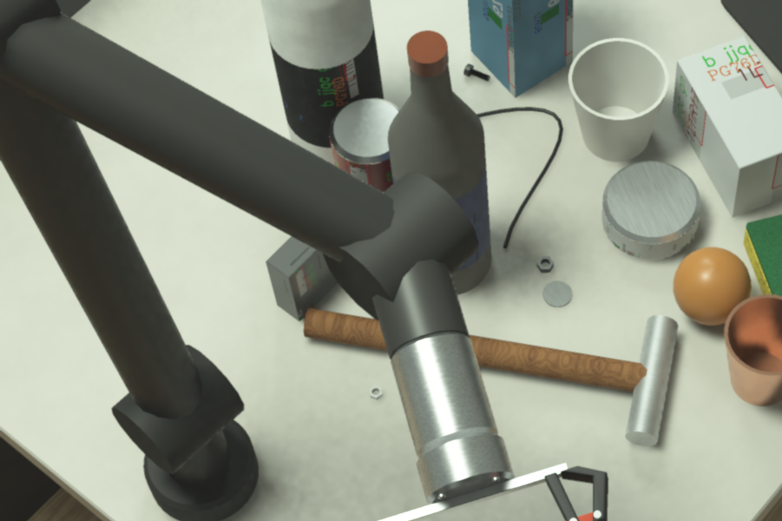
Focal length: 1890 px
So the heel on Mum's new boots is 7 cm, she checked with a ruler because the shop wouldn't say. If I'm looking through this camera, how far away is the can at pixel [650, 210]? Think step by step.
Real span ≈ 8.4 cm
Edge pixels: (602, 210), (699, 210)
Span in pixels = 699 - 602 = 97 px
Depth = focal length · real span / span in pixels = 1890 · 8.4 / 97 = 163.7 cm
